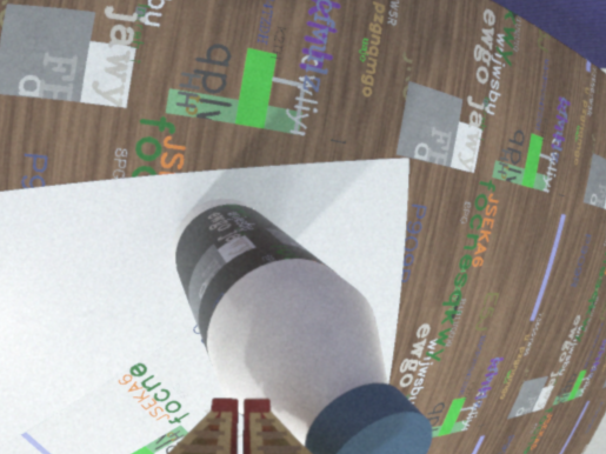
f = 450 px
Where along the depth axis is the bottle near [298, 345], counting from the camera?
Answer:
Roughly 118 millimetres from the viewpoint.
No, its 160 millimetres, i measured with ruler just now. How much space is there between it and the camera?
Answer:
It's 160 millimetres.
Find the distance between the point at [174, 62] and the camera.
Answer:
288 millimetres.
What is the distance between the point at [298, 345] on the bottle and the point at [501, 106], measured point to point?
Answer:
I get 362 millimetres.
